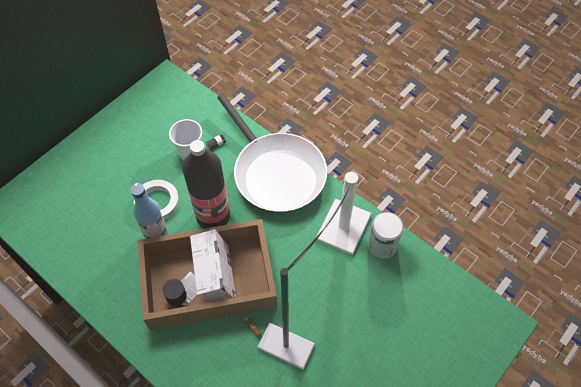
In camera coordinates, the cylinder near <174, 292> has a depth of 1.42m.
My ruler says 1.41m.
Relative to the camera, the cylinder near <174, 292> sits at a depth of 1.41m.
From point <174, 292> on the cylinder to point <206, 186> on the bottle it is 0.26m.
